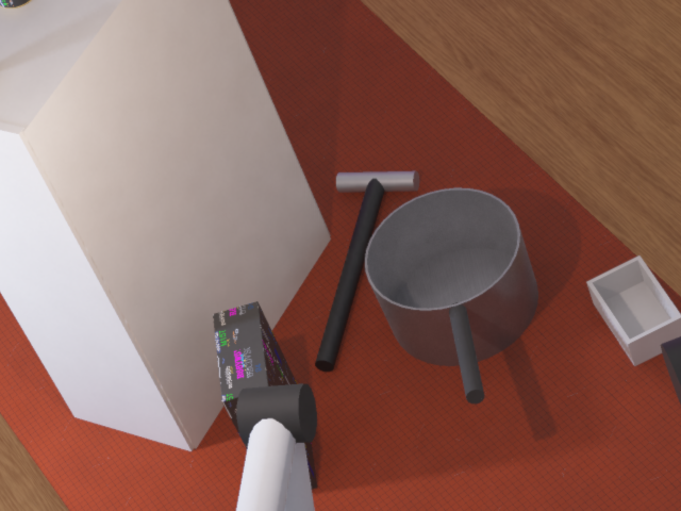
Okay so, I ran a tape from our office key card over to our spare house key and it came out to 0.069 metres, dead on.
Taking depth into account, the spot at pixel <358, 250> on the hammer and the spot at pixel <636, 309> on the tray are 0.39 metres apart.
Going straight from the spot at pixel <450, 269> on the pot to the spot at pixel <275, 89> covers 0.48 metres.
